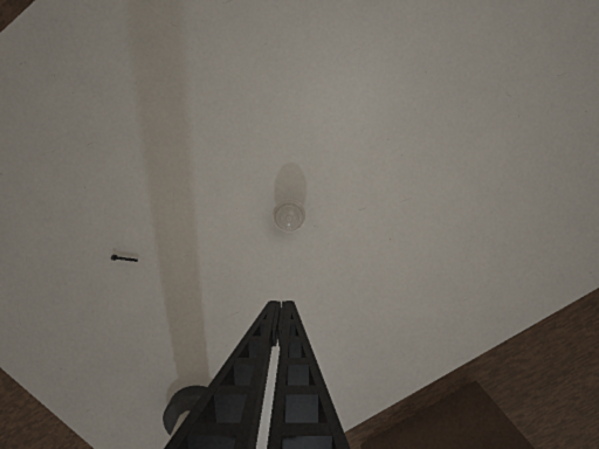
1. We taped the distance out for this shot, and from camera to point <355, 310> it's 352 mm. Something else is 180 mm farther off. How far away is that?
532 mm
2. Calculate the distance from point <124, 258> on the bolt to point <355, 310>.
312 mm
